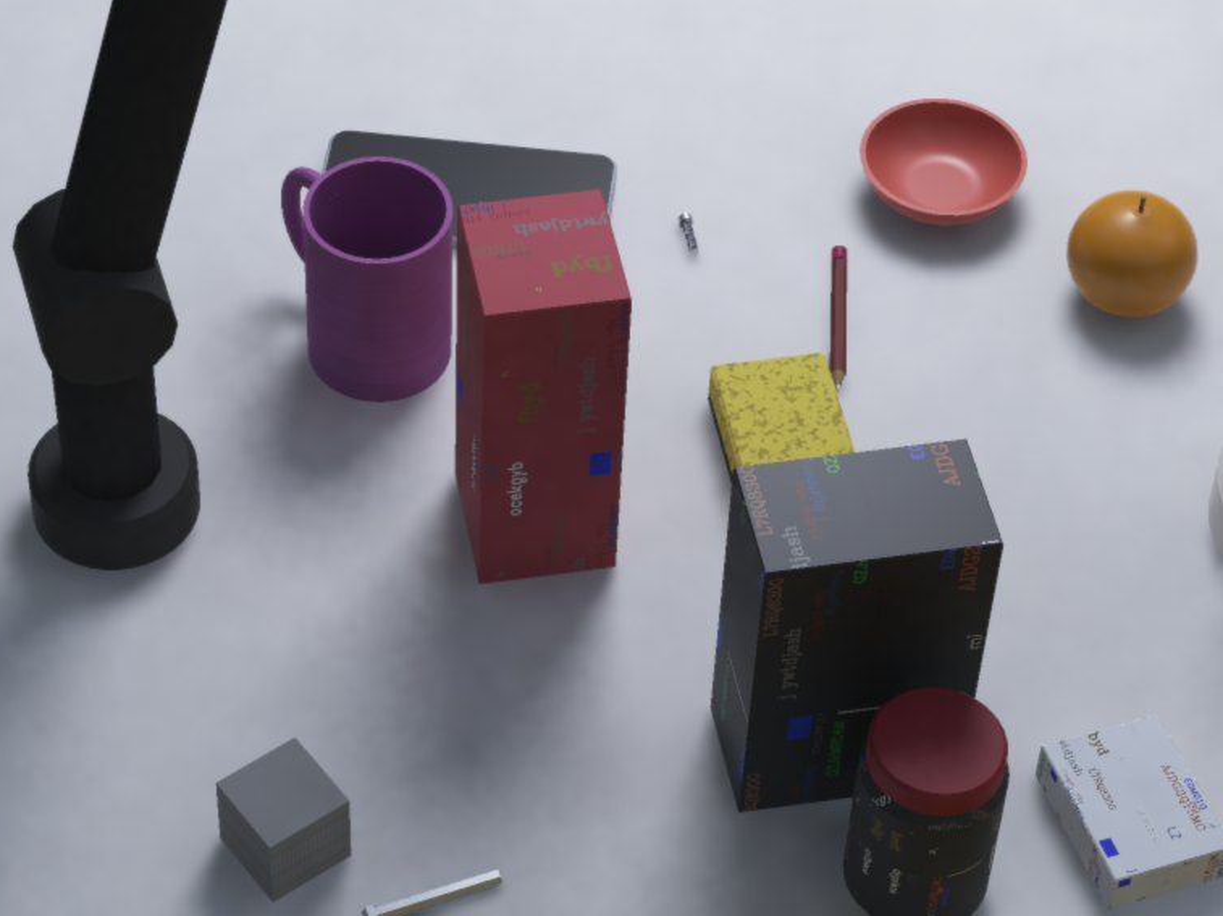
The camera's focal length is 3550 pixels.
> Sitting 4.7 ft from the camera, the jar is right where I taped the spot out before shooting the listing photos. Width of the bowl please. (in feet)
0.3 ft
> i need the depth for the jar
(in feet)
4.7 ft
